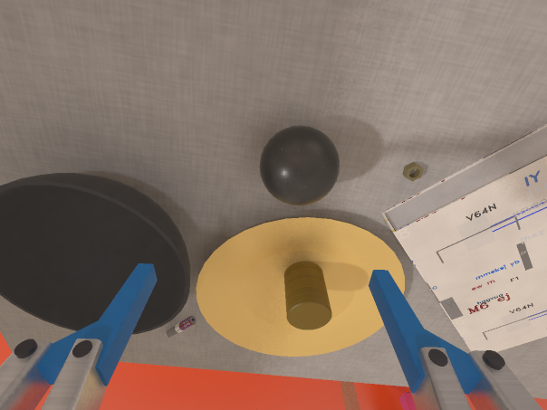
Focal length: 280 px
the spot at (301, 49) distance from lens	18 centimeters.
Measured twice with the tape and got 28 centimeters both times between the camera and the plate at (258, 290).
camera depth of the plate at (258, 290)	28 centimeters.
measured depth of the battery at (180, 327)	30 centimeters.
